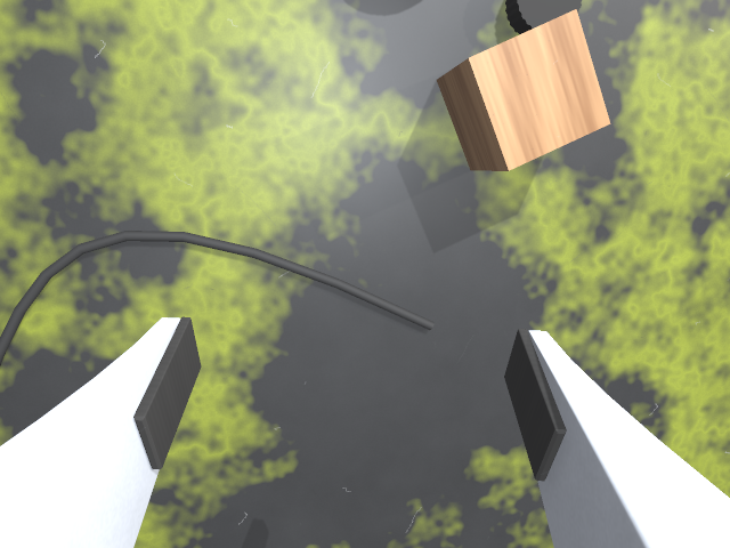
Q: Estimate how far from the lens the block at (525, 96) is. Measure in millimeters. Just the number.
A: 206
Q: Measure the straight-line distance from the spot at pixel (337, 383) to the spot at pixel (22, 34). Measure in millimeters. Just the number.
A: 224
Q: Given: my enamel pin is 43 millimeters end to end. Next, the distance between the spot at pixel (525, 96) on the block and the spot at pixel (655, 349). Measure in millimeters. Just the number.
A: 184
